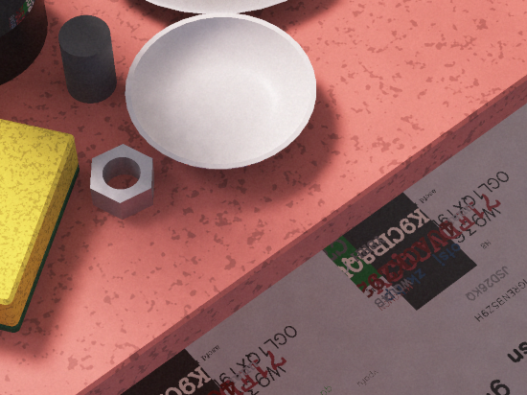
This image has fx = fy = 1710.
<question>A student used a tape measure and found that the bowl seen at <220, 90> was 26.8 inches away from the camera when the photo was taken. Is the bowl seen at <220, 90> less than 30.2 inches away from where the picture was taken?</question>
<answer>Yes</answer>
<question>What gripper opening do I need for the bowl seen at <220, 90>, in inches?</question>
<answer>2.9 inches</answer>
